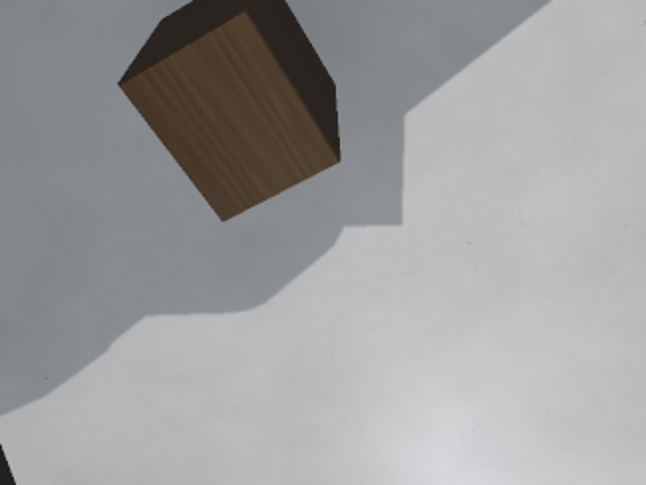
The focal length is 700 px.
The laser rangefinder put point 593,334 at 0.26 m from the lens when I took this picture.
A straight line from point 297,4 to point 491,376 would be 0.158 m long.
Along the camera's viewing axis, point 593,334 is 0.26 m out.
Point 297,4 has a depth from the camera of 0.193 m.
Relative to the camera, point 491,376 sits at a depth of 0.271 m.
